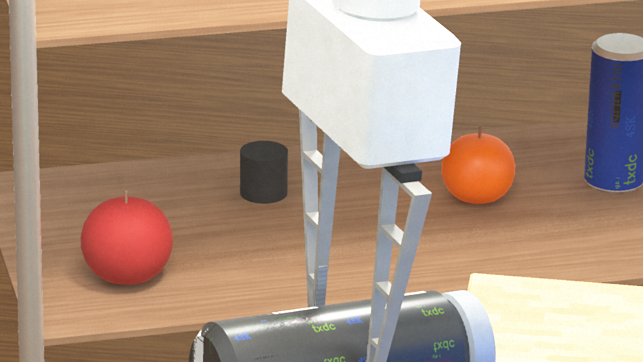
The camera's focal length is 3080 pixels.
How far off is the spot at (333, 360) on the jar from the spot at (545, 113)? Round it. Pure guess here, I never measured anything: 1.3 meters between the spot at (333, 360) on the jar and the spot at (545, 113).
Roughly 2.6 meters.
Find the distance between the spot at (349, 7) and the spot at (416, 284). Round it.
1.1 meters
